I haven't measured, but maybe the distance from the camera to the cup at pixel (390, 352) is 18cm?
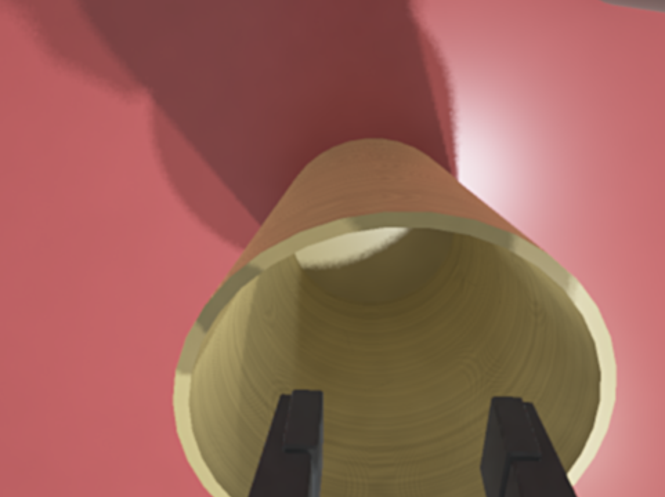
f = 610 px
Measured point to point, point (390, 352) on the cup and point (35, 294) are 13.2cm apart.
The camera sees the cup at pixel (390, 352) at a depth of 20cm.
